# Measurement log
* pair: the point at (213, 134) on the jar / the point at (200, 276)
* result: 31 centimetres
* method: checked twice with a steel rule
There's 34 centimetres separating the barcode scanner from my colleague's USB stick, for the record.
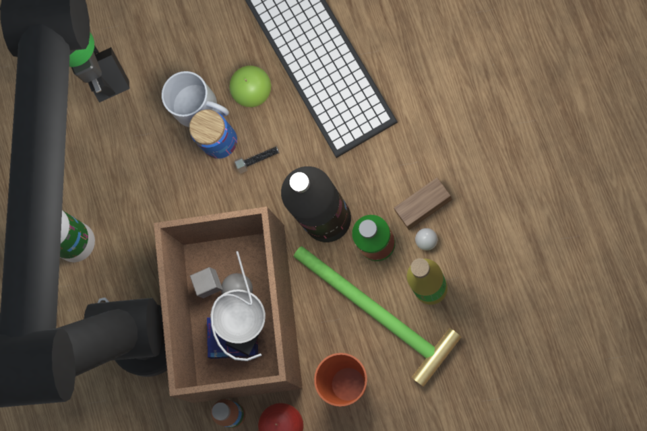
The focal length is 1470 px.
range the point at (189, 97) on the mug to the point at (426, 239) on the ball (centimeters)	65
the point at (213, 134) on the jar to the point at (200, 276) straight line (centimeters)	31
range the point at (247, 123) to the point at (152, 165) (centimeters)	24
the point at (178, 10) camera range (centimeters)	340
